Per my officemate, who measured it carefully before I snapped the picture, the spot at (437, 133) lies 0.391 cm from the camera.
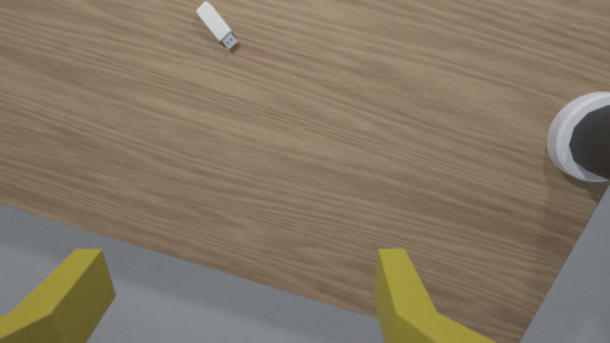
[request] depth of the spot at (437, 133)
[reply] It looks closer to 0.391 m, so I'd double-check that 0.391 cm.
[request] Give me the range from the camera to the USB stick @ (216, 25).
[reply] About 0.371 m.
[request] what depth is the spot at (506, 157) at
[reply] About 0.391 m.
